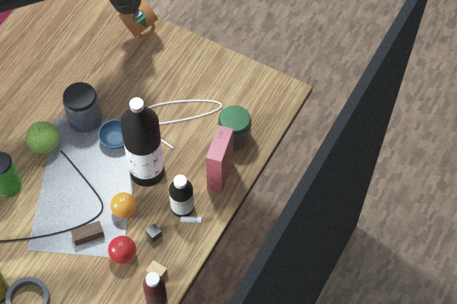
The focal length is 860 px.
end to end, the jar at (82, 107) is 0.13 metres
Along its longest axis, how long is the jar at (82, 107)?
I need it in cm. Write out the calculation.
True size = 13.0 cm (your figure)
There's nothing to calculate: the length is 13.0 cm.
